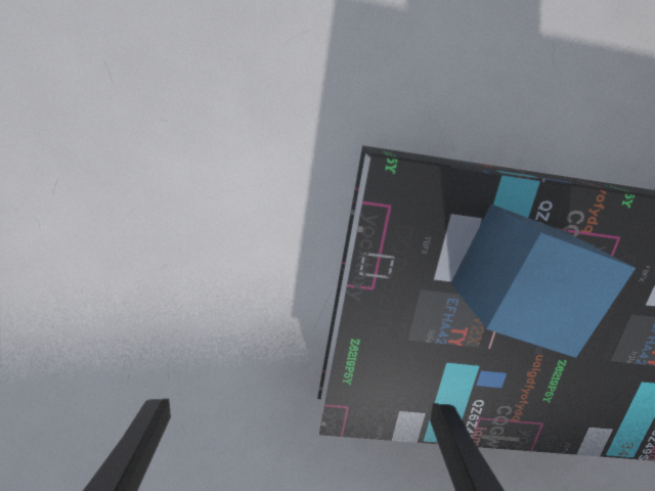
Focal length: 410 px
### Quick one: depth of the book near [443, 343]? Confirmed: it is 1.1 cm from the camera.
1.1 cm can't be right. It looks like about 19.2 cm.

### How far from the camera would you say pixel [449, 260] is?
Roughly 17.8 cm from the viewpoint.

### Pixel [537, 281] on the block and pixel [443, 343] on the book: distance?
Around 6.4 cm.

